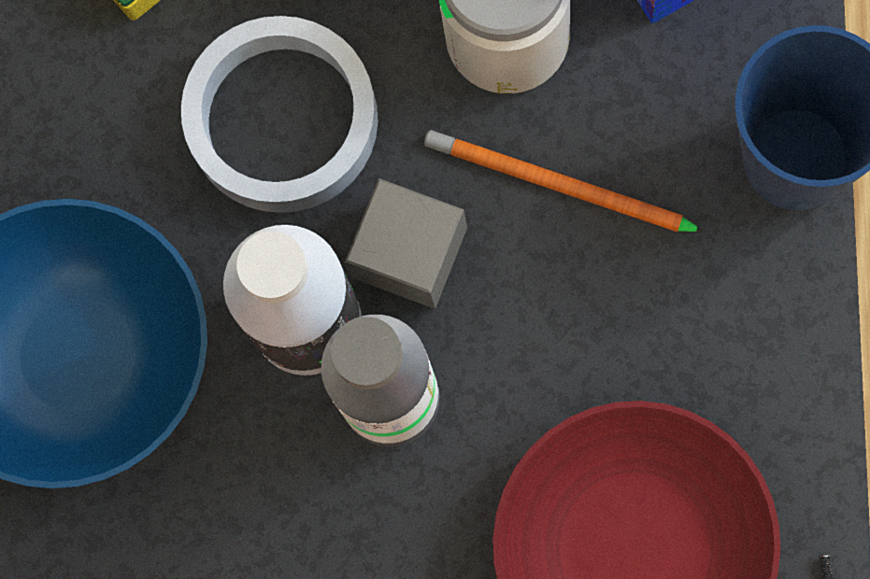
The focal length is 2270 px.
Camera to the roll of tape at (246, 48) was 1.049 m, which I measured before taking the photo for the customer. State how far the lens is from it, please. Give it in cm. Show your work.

Distance from the camera ≈ 104.9 cm (given)
Answer: 104.9 cm
